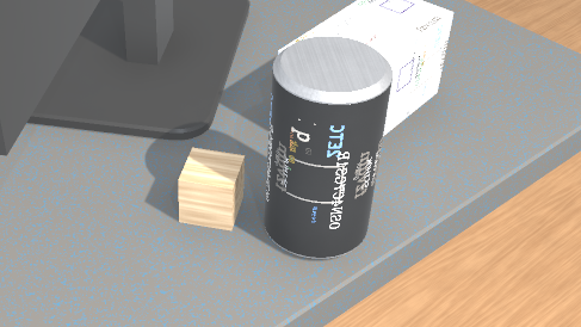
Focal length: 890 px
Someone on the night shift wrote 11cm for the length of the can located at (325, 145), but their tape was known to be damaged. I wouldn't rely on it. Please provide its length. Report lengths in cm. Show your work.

Depth ≈ 52.5 cm
Opposite edges: (321, 258), (334, 37)
Size in the image = √((334 - 321)² + (258 - 37)²) = 221 px
Physical size = depth × size in the image / focal length = 52.5 × 221 / 890 = 13.0 cm
